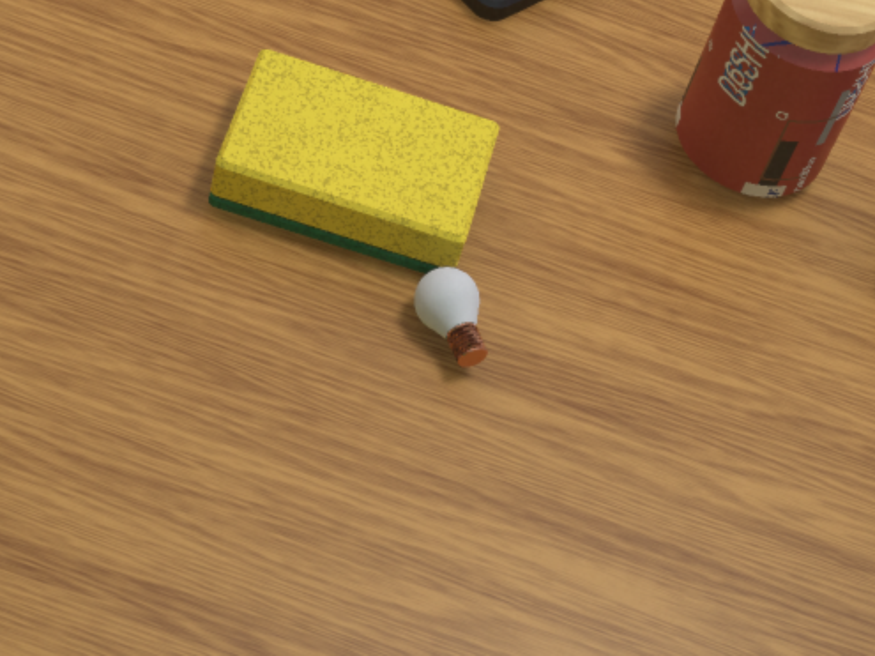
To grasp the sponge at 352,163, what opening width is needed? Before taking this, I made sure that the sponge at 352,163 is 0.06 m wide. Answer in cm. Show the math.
Actual size = 6.0 cm (from the question)
Answer: 6.0 cm
